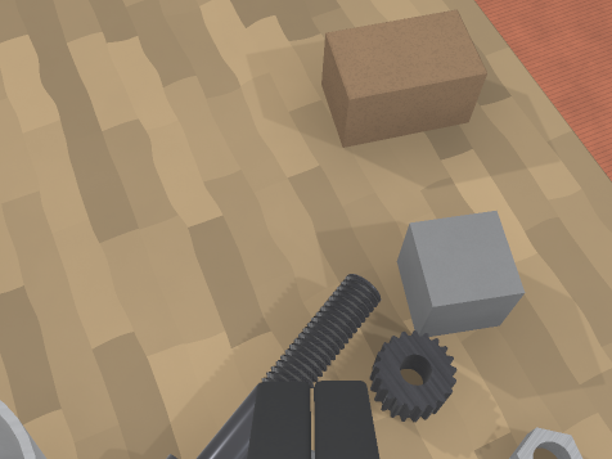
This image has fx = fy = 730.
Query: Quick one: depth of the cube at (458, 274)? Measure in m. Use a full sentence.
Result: The cube at (458, 274) sits 0.315 m from the camera.
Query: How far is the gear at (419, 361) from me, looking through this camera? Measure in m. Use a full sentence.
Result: The gear at (419, 361) sits 0.325 m from the camera.
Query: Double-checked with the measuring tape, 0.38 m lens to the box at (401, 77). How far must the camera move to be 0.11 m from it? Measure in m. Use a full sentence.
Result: Going by the figure you gave, it's 0.27 m.
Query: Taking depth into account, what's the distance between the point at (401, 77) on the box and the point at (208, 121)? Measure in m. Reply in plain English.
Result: Straight-line distance, the point at (401, 77) on the box to the point at (208, 121): 0.115 m.
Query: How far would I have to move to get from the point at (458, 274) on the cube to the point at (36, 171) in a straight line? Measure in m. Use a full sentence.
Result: The point at (458, 274) on the cube and the point at (36, 171) are 0.235 m apart.
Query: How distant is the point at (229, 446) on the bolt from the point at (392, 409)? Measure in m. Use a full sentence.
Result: The straight-line distance between the point at (229, 446) on the bolt and the point at (392, 409) is 0.079 m.
